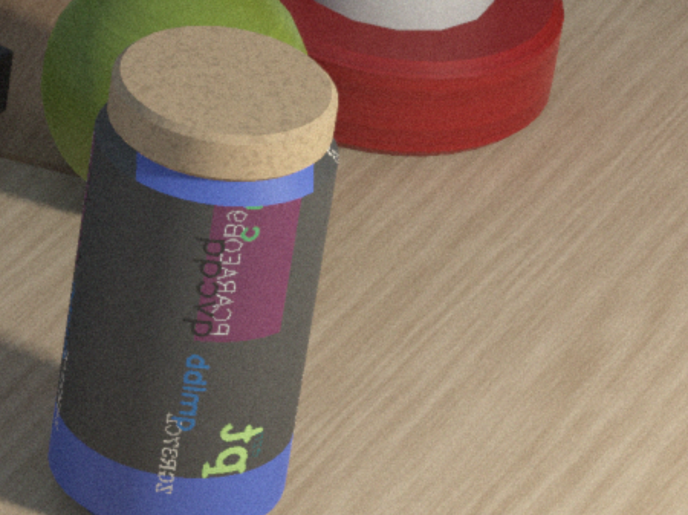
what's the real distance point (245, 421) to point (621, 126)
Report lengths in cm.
30cm
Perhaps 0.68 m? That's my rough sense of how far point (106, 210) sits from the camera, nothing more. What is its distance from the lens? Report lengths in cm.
171cm
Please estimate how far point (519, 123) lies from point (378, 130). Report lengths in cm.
5cm
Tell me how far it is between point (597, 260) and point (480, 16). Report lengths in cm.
10cm
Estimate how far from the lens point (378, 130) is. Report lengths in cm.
195cm
